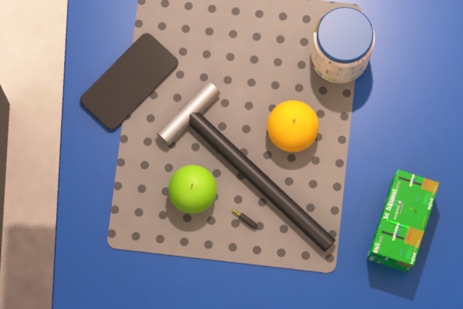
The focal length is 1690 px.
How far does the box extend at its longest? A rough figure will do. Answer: about 14 centimeters
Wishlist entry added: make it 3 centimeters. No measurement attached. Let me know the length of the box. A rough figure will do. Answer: about 14 centimeters
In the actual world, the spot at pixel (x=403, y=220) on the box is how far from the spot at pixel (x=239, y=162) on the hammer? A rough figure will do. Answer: about 26 centimeters
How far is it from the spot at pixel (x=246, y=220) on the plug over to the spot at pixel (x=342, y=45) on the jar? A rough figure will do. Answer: about 29 centimeters
